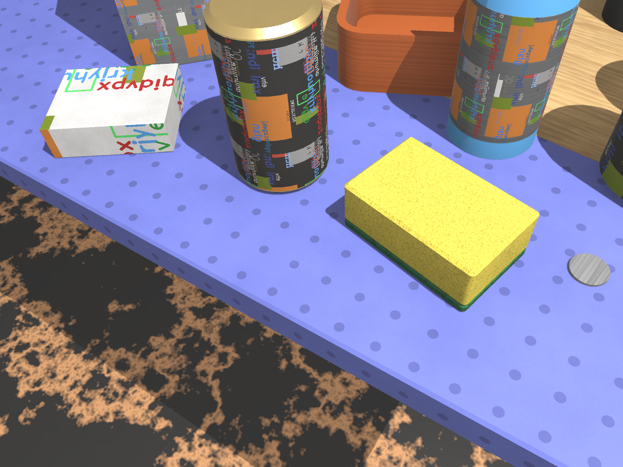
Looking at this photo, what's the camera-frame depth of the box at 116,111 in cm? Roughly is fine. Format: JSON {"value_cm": 40}
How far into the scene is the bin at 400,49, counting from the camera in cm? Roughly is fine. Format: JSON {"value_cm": 41}
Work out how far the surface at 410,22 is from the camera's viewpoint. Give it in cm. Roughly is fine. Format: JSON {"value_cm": 50}
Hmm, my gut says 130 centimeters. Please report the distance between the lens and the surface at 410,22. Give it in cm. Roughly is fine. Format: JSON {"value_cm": 50}
